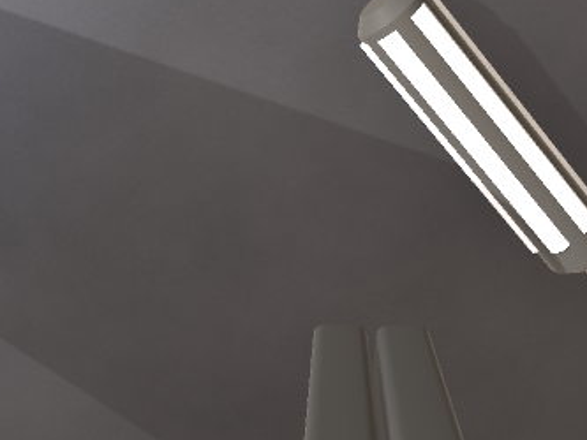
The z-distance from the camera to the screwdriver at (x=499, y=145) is 8.3 inches.
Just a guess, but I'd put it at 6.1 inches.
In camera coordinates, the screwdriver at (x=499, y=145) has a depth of 8.3 inches.
